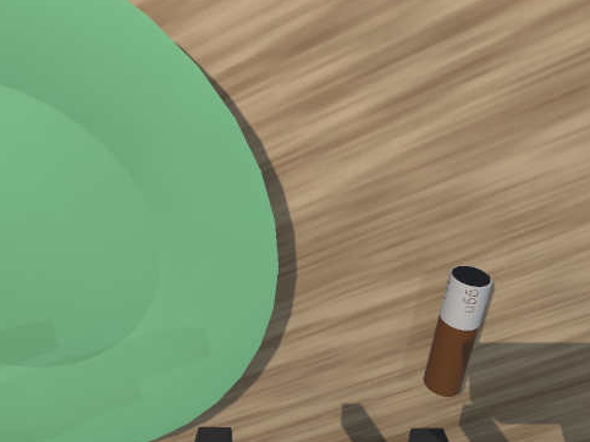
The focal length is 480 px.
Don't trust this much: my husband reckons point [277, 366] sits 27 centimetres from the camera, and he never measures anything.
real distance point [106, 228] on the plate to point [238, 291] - 6.4 centimetres
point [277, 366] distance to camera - 24.9 centimetres
